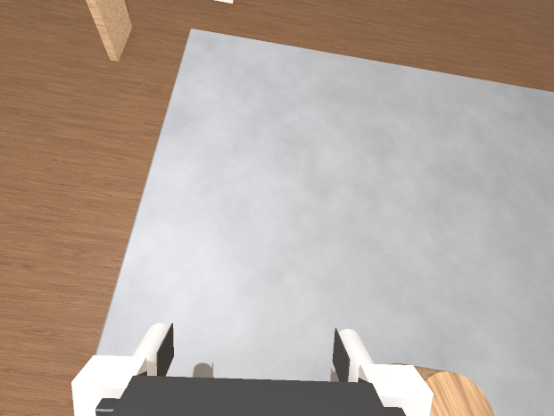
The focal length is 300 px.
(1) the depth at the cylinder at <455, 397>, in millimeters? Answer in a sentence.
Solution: Seen from the camera, the cylinder at <455, 397> lies at a depth of 222 mm.
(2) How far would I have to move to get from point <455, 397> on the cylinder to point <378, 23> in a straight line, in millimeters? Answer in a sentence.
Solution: Measured point to point, point <455, 397> on the cylinder and point <378, 23> are 1899 mm apart.
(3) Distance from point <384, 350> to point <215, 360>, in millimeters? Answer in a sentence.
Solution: Taking depth into account, point <215, 360> and point <384, 350> are 158 mm apart.
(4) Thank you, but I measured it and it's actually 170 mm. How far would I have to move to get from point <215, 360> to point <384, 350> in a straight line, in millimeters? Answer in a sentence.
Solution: The segment joining point <215, 360> and point <384, 350> has a length of 170 mm.
